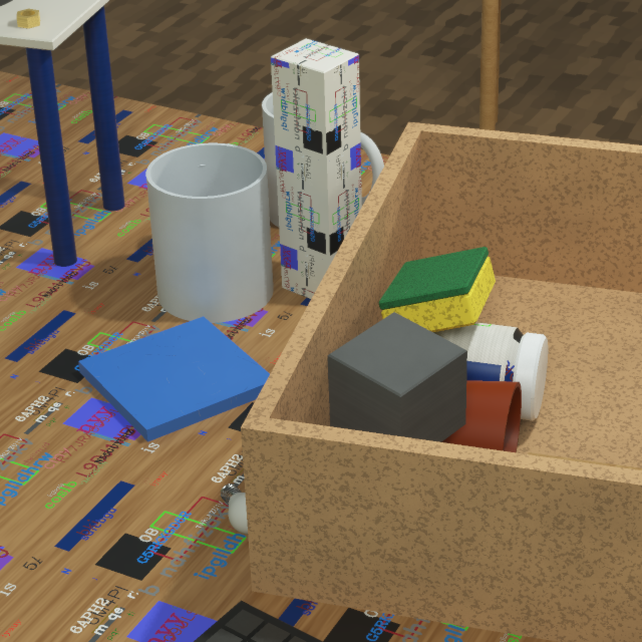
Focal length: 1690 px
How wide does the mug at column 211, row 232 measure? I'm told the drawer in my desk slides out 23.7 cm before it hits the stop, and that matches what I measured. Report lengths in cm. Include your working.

Depth ≈ 124.6 cm
Edges: (151, 236), (269, 229)
Span in the image = √((269 - 151)² + (236 - 229)²) = 118 px
True span = depth × span in the image / focal length = 124.6 × 118 / 1690 = 8.7 cm
